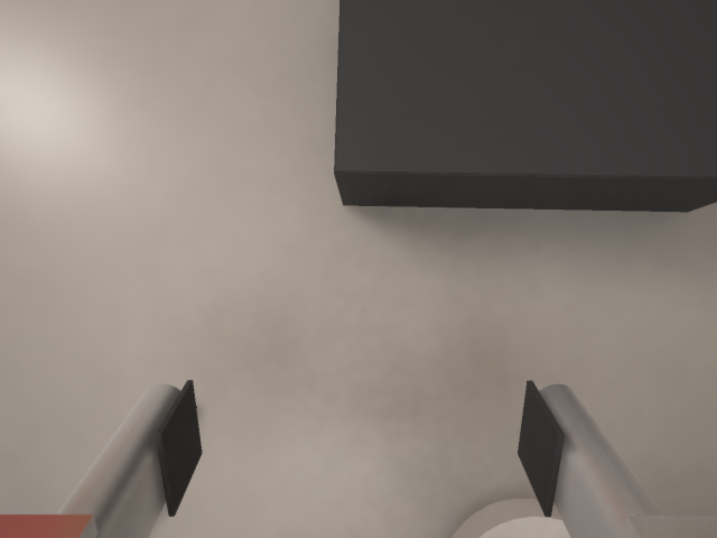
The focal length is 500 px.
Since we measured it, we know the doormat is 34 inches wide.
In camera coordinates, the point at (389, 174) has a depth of 6.7 inches.
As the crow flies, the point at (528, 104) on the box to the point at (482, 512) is 6.2 inches.
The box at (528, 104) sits 6.7 inches from the camera.
